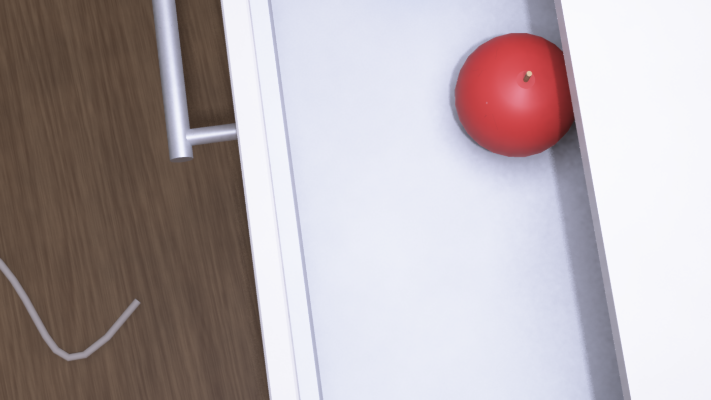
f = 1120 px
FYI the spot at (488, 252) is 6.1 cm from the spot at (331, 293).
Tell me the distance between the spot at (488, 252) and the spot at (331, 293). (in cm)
6.1
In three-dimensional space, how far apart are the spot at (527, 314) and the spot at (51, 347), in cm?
33.9
